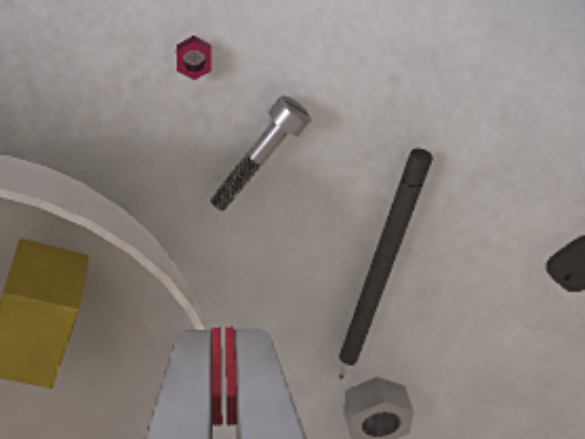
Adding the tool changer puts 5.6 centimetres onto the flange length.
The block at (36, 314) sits 25.6 centimetres from the camera.
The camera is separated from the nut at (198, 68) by 24.6 centimetres.
